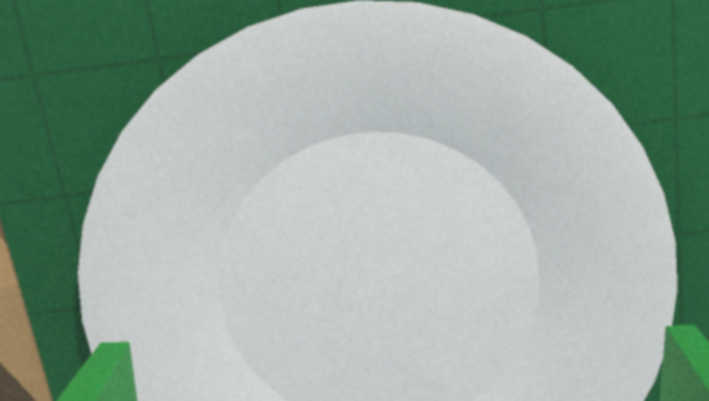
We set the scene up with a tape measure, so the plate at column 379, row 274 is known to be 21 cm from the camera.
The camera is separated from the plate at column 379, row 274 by 21 cm.
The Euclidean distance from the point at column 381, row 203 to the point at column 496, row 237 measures 3 cm.
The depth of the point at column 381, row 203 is 20 cm.
